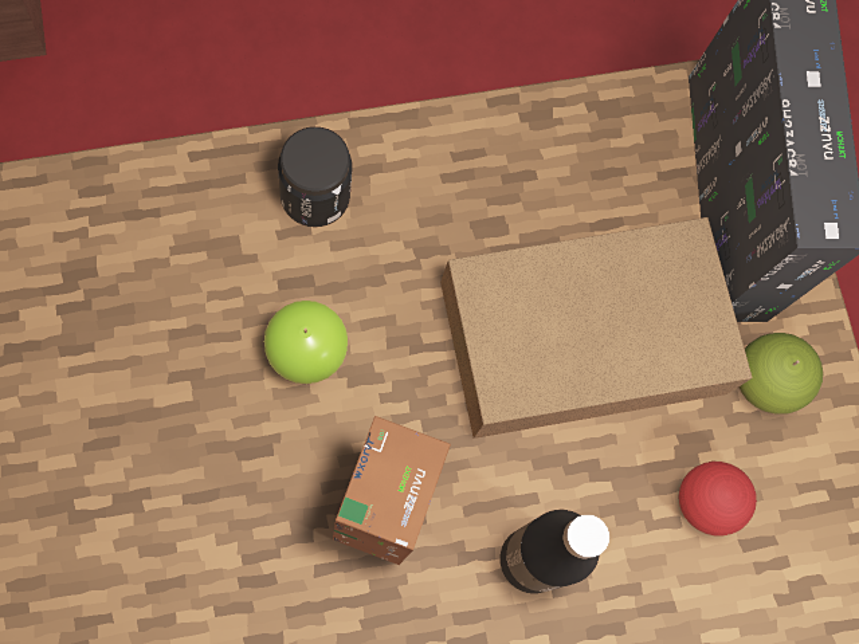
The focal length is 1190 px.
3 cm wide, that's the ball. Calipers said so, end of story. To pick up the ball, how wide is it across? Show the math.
Actual span = 3.0 cm, as given
Answer: 3.0 cm
